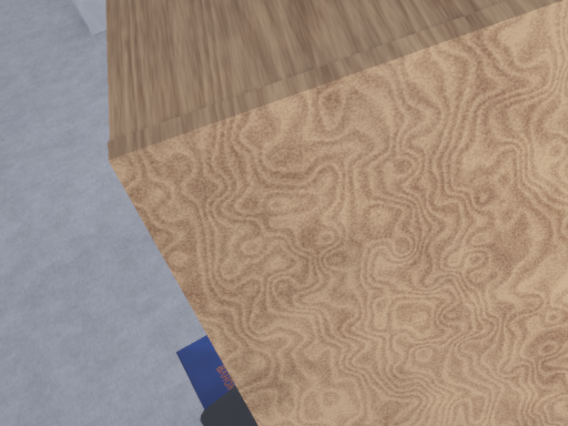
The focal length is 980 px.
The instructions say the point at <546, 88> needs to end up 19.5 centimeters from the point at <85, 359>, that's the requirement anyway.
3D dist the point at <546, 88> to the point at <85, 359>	201.5 centimeters
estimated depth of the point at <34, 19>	383.3 centimeters
